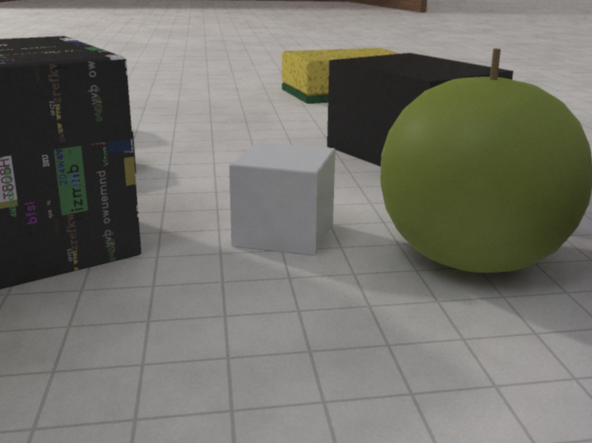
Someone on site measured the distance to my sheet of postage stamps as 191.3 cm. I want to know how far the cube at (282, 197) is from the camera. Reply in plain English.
Around 24.2 cm.
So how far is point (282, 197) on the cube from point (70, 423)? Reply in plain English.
Approximately 11 cm.
